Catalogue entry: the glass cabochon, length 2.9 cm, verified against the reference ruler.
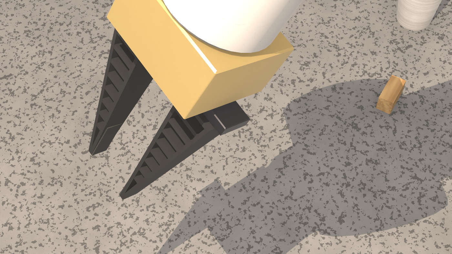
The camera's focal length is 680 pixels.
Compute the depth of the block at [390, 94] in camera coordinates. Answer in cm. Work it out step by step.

Real span ~ 4.6 cm
Edge pixels: (381, 110), (399, 78)
Span in the image = sqrt((399 - 381)**2 + (110 - 78)**2) = 37 px
Depth = focal length * real span / span in the image = 680 * 4.6 / 37 = 84.5 cm
